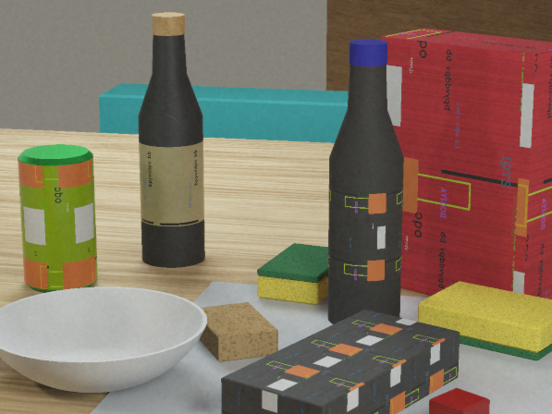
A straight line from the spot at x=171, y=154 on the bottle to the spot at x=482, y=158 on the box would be 29 cm long.
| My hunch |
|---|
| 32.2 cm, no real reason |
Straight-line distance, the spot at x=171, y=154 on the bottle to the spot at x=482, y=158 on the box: 29 cm.
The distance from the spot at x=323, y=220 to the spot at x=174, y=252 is 21.7 cm.
